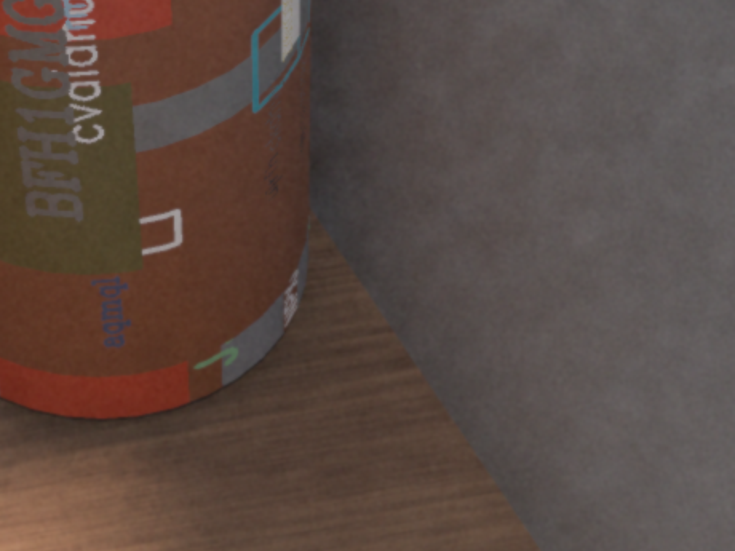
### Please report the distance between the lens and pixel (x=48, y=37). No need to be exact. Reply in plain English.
33 cm, roughly.

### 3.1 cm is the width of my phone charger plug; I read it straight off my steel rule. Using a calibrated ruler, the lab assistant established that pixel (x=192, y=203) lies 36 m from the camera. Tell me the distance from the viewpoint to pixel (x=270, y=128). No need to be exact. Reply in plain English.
Pixel (x=270, y=128) sits about 37 cm away.

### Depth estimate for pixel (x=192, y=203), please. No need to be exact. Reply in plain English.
That 36 m doesn't fit this picture. I'd estimate 36 cm.

